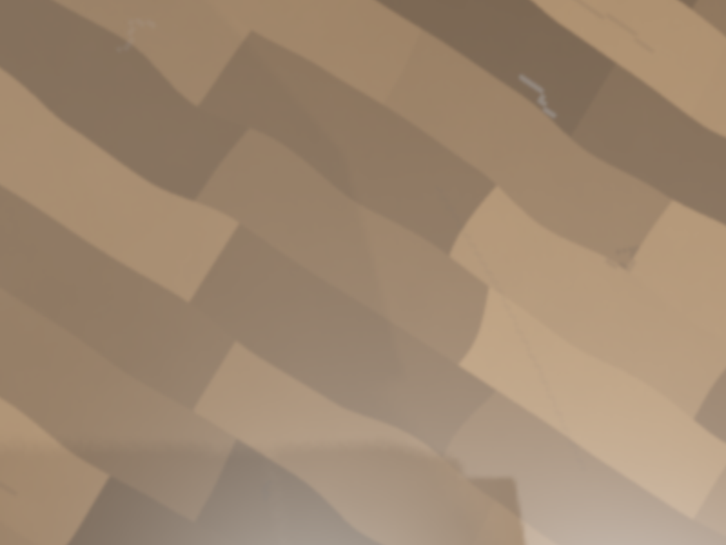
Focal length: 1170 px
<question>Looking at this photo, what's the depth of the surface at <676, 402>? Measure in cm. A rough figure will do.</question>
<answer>15 cm</answer>
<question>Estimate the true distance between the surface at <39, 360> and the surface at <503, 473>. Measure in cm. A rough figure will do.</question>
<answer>6 cm</answer>
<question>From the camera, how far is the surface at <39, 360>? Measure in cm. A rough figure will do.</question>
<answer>13 cm</answer>
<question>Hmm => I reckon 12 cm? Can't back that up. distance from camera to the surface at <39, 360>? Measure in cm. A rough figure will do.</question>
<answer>13 cm</answer>
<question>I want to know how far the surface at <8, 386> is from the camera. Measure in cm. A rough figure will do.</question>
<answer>13 cm</answer>
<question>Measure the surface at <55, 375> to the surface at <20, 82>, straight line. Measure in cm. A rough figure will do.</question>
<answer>3 cm</answer>
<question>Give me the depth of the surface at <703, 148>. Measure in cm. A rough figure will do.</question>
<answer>15 cm</answer>
